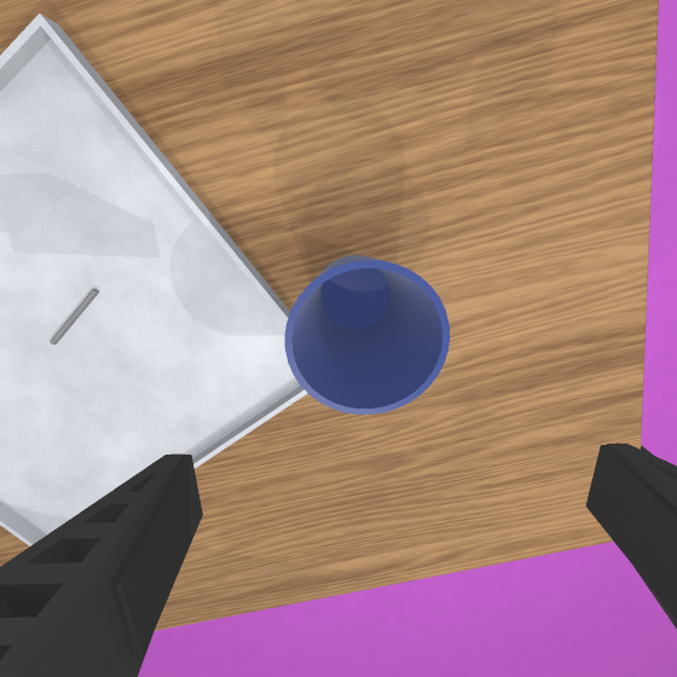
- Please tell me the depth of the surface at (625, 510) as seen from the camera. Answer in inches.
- 2.8 inches
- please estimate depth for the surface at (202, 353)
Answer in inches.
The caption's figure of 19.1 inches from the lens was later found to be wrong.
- 9.5 inches
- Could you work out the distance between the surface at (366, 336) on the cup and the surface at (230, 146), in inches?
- 4.9 inches
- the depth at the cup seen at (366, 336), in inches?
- 8.9 inches
